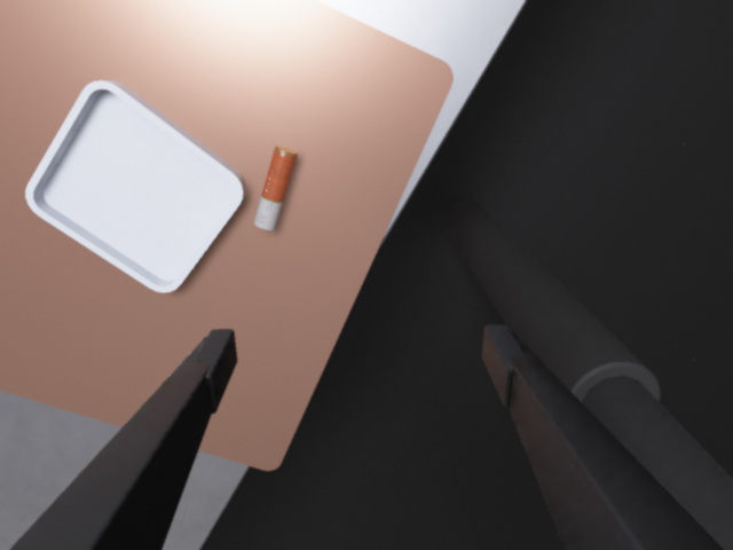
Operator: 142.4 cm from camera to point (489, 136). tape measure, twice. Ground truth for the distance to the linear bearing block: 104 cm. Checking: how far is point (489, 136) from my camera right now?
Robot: 142.4 cm.
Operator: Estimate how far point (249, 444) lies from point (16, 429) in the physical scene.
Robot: About 30.9 cm.
